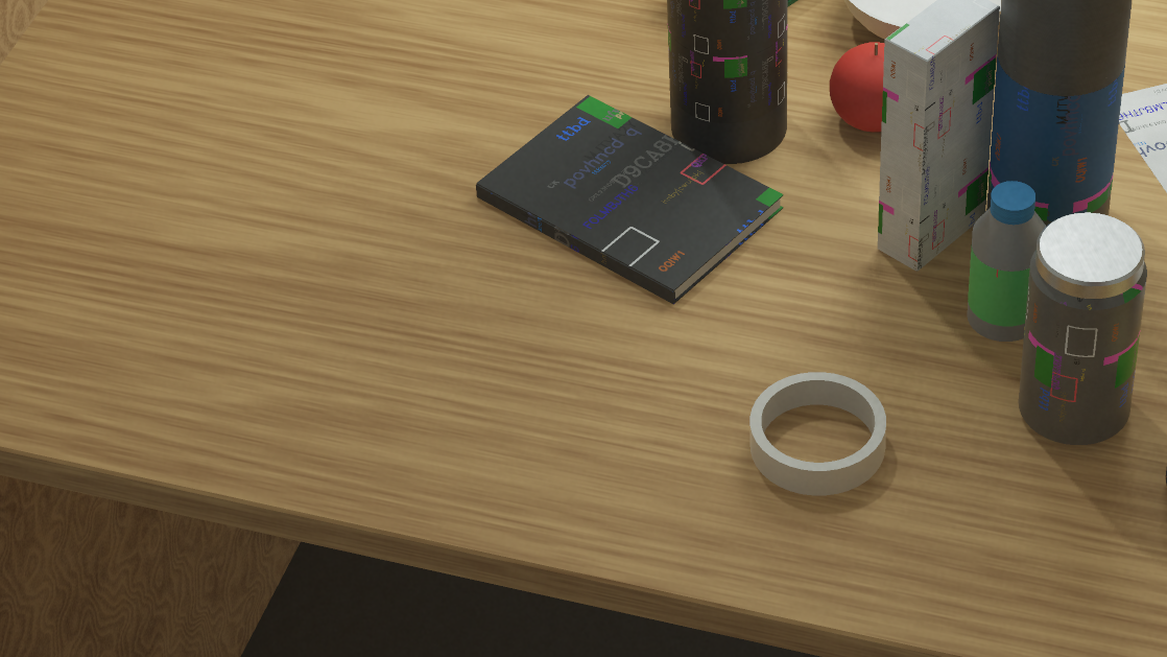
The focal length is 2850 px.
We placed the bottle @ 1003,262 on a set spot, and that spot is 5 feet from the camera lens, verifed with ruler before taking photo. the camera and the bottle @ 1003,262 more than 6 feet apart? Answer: No
